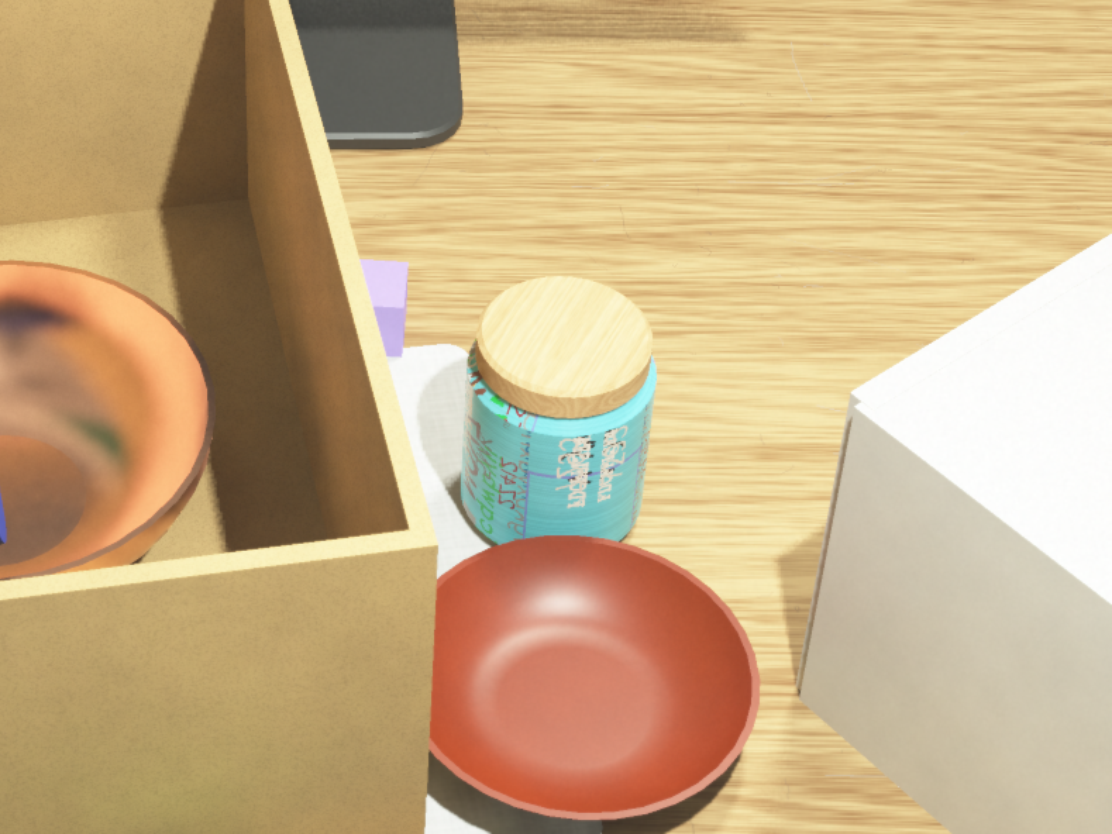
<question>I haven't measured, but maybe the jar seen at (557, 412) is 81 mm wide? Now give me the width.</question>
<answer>72 mm</answer>
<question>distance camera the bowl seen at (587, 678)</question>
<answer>1001 mm</answer>
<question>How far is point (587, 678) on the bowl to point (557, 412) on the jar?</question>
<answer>103 mm</answer>
